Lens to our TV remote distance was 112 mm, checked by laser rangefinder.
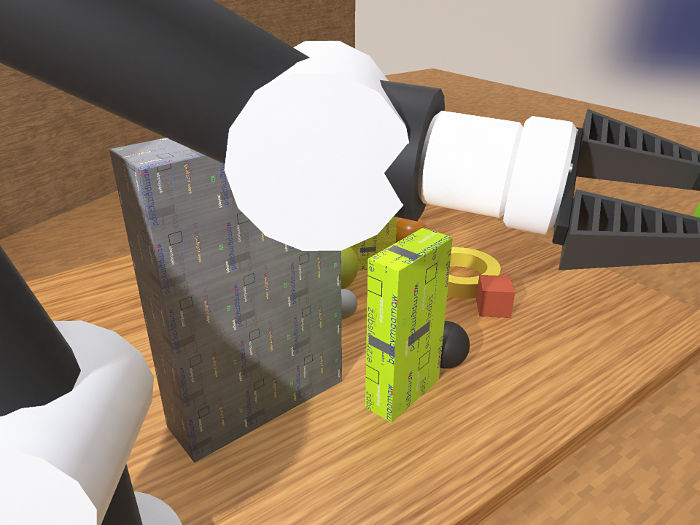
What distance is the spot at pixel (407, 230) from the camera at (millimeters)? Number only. 914
